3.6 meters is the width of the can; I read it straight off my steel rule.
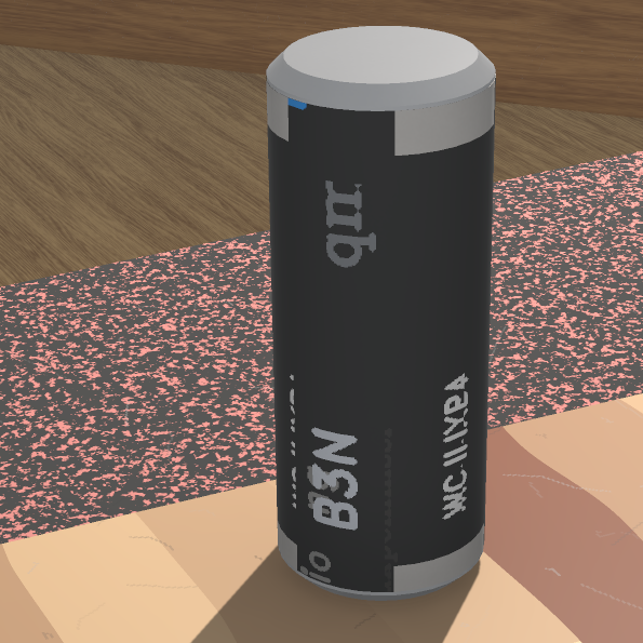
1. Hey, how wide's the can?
It looks closer to 0.05 meters, so I'd double-check that 3.6 meters.
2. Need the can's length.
0.14 meters
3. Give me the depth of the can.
0.48 meters
